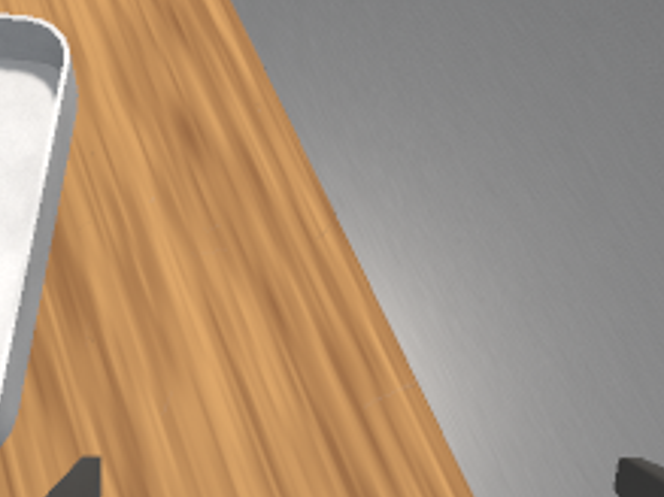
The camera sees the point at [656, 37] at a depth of 137.7 centimetres.
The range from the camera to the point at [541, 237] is 117 centimetres.
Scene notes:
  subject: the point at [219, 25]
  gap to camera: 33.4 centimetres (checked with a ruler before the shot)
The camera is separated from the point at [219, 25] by 33.4 centimetres.
